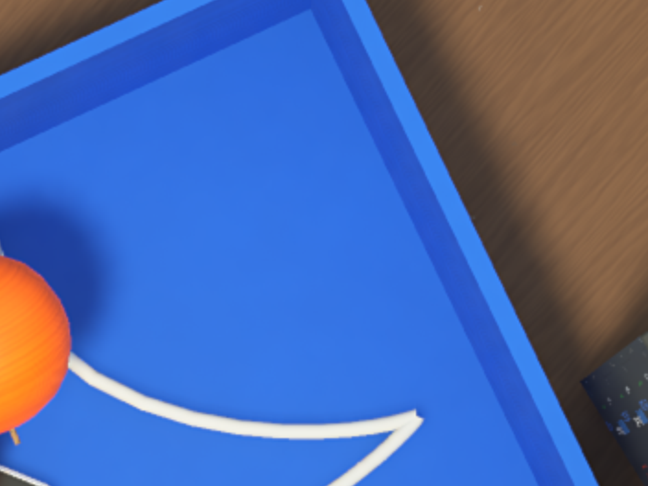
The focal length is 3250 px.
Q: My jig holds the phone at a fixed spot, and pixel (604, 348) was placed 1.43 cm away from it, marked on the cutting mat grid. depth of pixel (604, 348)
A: 1.43 cm can't be right. It looks like about 1.43 m.
